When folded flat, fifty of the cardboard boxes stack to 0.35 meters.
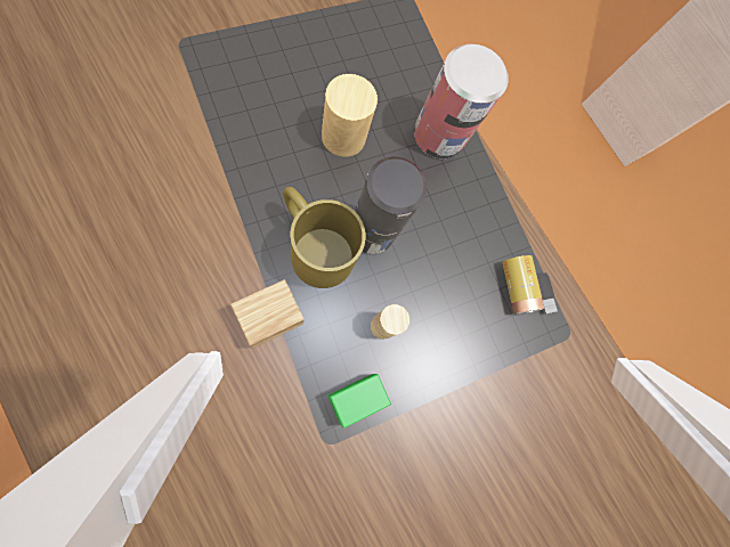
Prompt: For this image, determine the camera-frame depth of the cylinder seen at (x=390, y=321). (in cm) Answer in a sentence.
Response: The depth of the cylinder seen at (x=390, y=321) is 42.3 centimeters.

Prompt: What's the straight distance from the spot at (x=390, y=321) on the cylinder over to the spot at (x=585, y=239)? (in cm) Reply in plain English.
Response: Straight-line distance, the spot at (x=390, y=321) on the cylinder to the spot at (x=585, y=239): 133.1 centimeters.

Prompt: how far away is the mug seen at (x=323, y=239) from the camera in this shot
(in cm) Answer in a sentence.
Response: The mug seen at (x=323, y=239) has a depth from the camera of 48.7 centimeters.

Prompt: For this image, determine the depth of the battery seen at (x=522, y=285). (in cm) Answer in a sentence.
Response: The z-distance from the camera to the battery seen at (x=522, y=285) is 48.3 centimeters.

